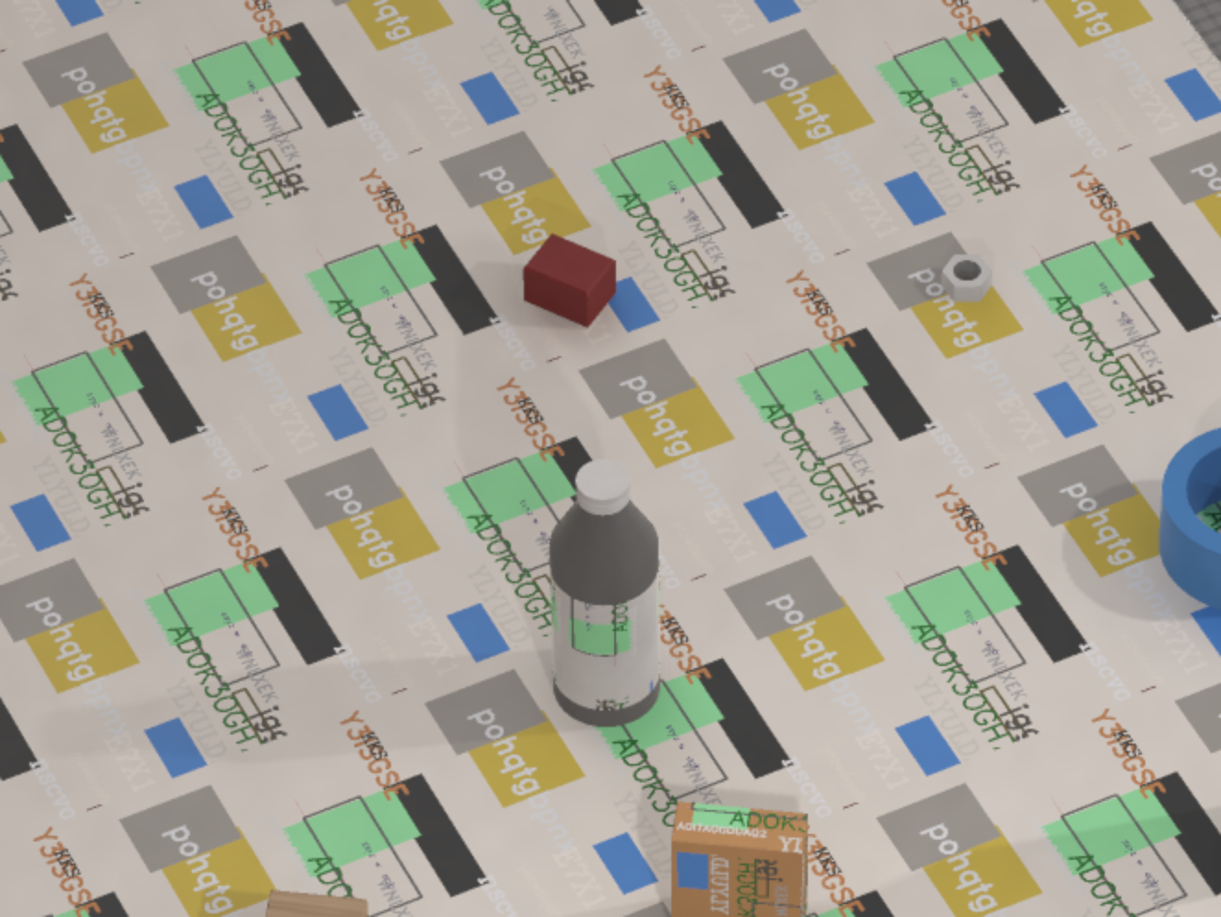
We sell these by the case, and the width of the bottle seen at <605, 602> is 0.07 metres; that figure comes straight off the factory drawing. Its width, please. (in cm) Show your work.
Physical span = 7.0 cm (your figure)
No estimate is needed, so the answer is 7.0 cm.
